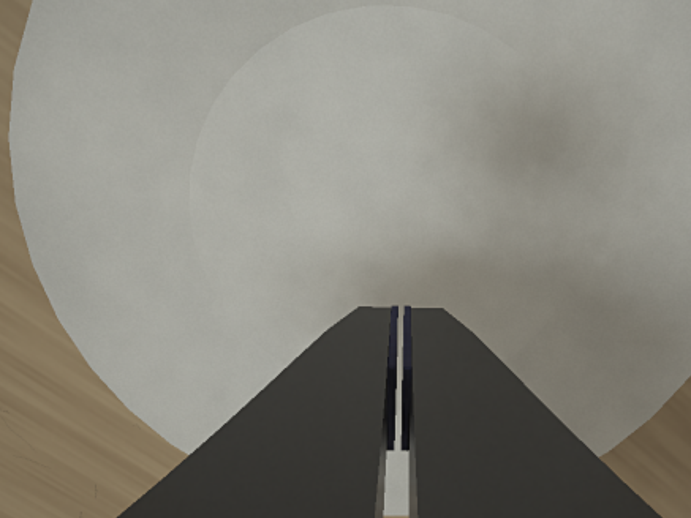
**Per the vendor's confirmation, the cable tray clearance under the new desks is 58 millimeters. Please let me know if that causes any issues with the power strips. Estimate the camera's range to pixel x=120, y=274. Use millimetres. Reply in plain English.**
The range from the camera to pixel x=120, y=274 is 192 millimeters.

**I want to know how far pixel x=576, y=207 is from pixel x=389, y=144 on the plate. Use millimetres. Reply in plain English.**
Pixel x=389, y=144 on the plate and pixel x=576, y=207 are 68 millimeters apart.

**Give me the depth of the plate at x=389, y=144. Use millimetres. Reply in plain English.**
In camera coordinates, the plate at x=389, y=144 has a depth of 172 millimeters.

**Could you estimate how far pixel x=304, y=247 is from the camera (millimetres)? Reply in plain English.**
The distance between the lens and pixel x=304, y=247 is 188 millimeters.

